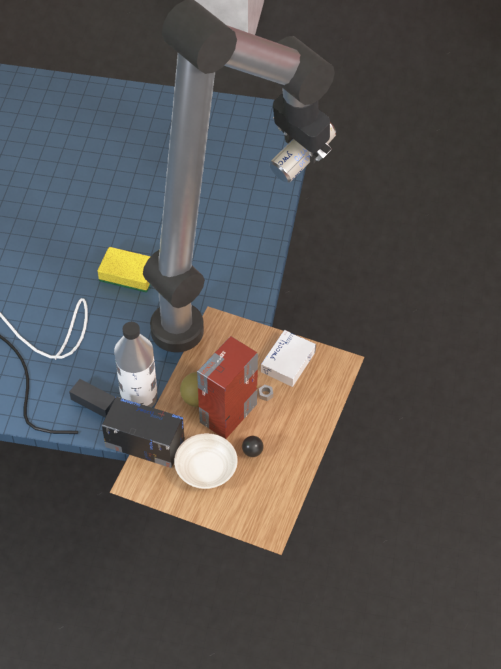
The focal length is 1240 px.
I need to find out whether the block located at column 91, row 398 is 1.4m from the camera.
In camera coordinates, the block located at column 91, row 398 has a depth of 2.32m.
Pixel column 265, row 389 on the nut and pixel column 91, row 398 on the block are 0.33m apart.
